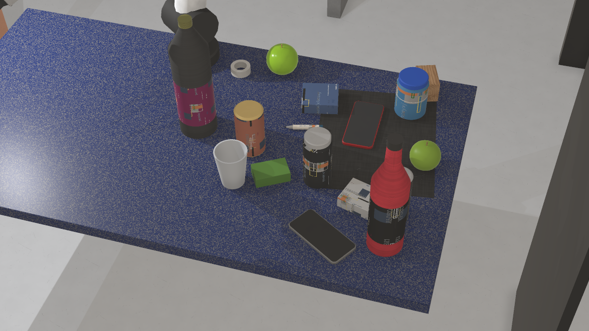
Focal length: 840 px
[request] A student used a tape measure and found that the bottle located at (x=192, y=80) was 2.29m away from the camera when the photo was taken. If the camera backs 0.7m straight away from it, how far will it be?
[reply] 2.99m
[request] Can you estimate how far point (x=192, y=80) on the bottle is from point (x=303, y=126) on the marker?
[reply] around 0.37m
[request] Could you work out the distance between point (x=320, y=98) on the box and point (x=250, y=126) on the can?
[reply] around 0.3m
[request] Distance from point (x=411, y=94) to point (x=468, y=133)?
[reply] around 1.54m
